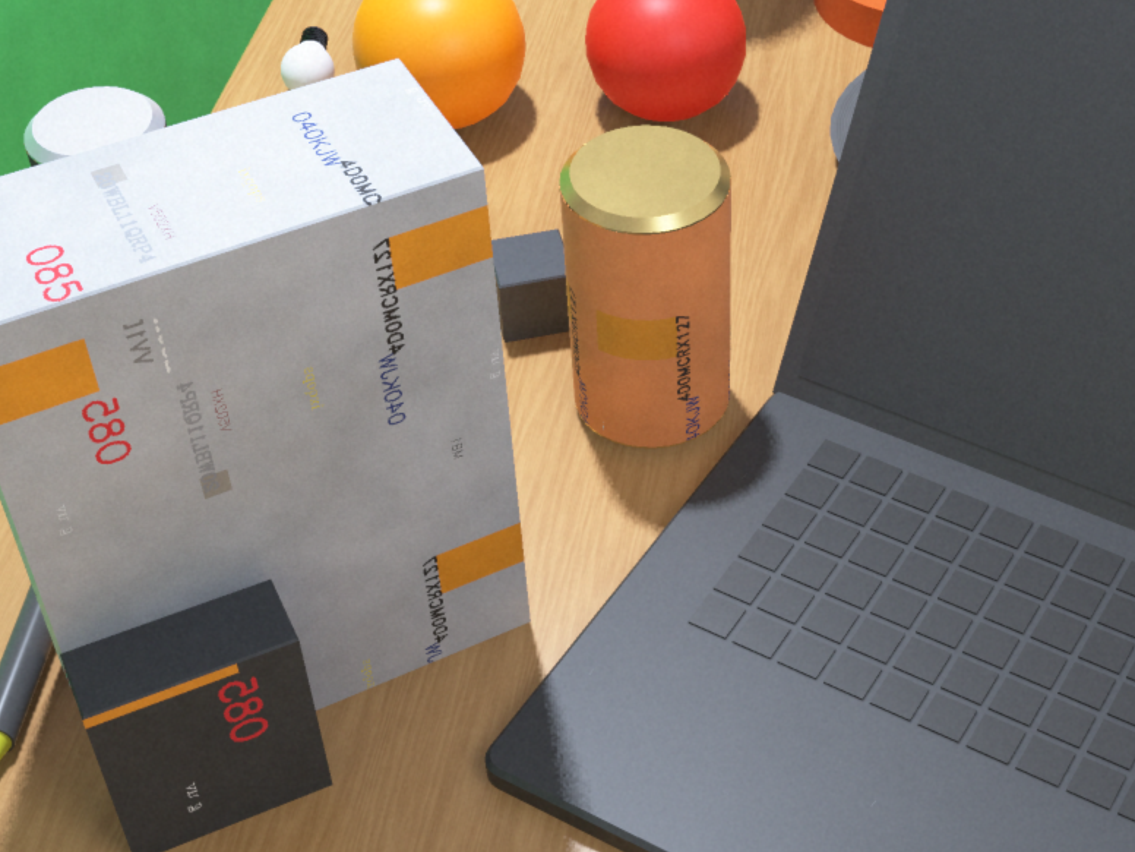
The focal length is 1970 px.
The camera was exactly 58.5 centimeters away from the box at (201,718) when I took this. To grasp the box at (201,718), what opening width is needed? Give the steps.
Distance = 58.5 cm (your figure)
Opposite edges: (96, 758), (307, 680)
Size in the image = sqrt((307 - 96)^2 + (758 - 680)^2) = 225 px
Physical size = distance * size in the image / focal length = 58.5 * 225 / 1970 = 6.7 cm
